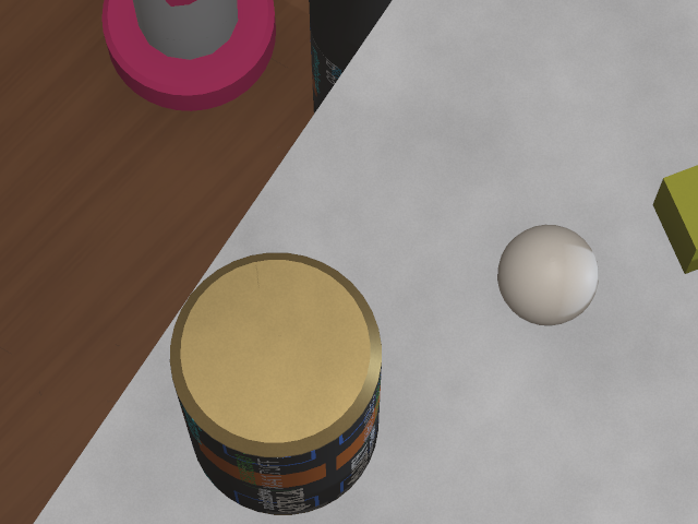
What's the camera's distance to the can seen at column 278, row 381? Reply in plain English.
Seen from the camera, the can seen at column 278, row 381 lies at a depth of 29.7 inches.

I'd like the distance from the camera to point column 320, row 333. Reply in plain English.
Relative to the camera, point column 320, row 333 sits at a depth of 29.9 inches.

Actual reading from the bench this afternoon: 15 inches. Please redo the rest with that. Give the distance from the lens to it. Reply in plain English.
Point column 320, row 333 sits 15 inches from the camera.

